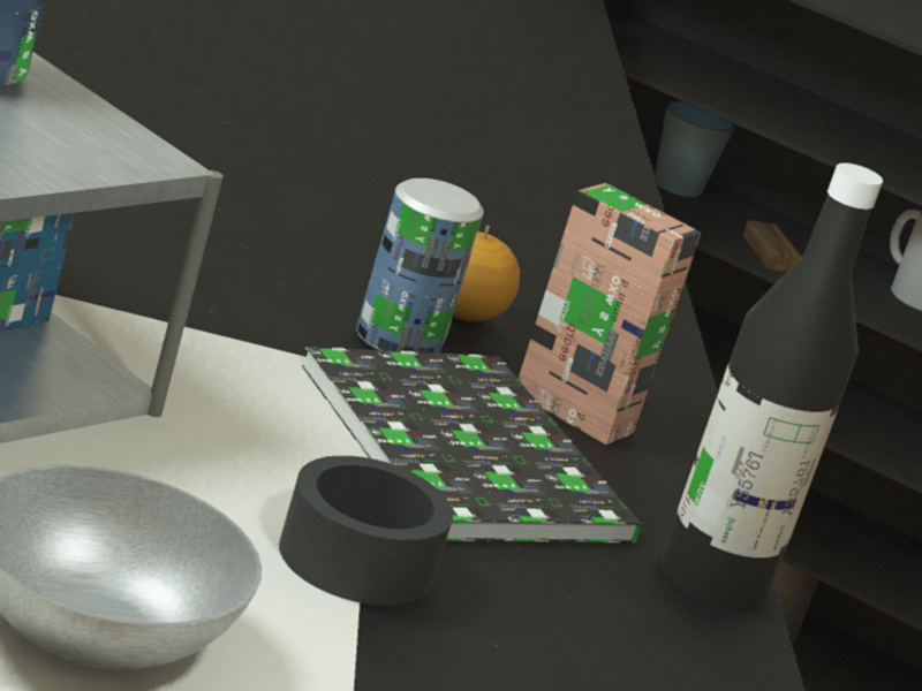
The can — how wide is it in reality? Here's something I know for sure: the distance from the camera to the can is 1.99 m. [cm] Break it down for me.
Depth = 199.0 cm (from the question)
Opposite edges: (377, 256), (462, 281)
Size in the image = sqrt((462 - 377)^2 + (281 - 256)^2) = 89 px
Focal length ≈ 2750 px
Physical size = depth * size in the image / focal length = 199.0 * 89 / 2750 = 6.4 cm
